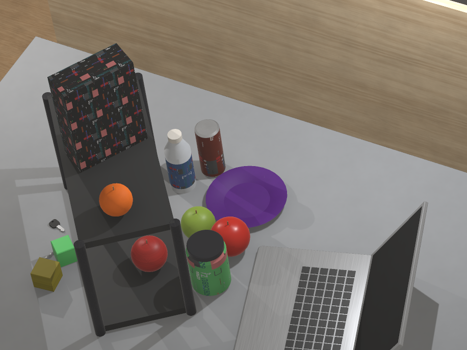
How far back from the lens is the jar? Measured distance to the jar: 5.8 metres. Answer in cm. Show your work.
Depth = 580.0 cm (from the question)
No estimate is needed, so the answer is 580.0 cm.
